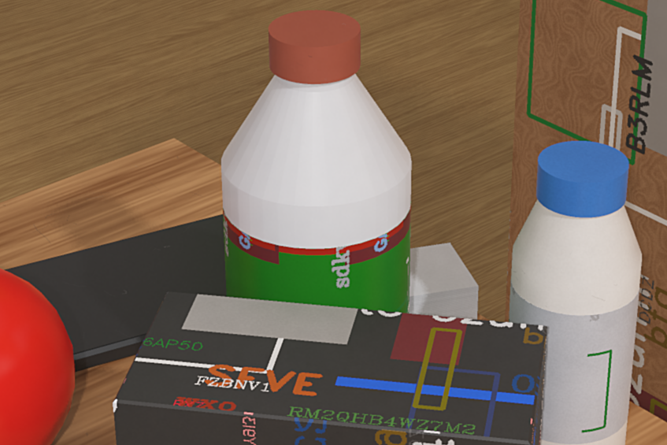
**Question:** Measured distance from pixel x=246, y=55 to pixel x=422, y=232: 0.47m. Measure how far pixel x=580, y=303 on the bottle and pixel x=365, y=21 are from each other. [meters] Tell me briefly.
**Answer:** The direct distance between pixel x=580, y=303 on the bottle and pixel x=365, y=21 works out to 1.841 m.

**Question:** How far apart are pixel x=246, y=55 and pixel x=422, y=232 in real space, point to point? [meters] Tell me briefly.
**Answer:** The vector from pixel x=246, y=55 to pixel x=422, y=232 has a length of 0.47 m.

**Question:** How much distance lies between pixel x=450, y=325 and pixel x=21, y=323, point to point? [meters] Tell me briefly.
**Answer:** The distance from pixel x=450, y=325 to pixel x=21, y=323 is 0.108 m.

